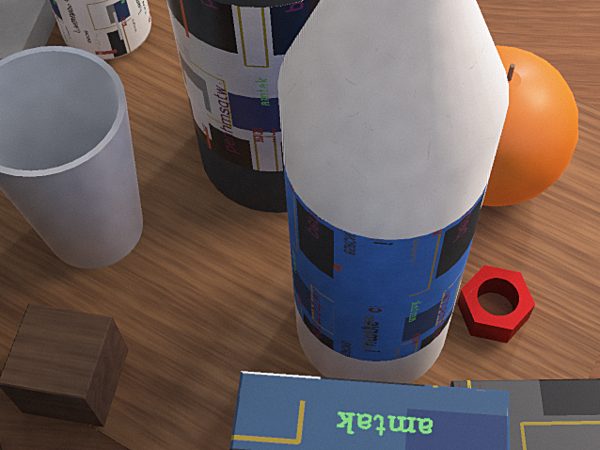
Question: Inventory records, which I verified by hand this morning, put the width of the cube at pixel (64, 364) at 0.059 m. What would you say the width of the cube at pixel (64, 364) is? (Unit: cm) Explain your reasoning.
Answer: True size ≈ 5.9 cm, as given
No estimate is needed, so the answer is 5.9 cm.
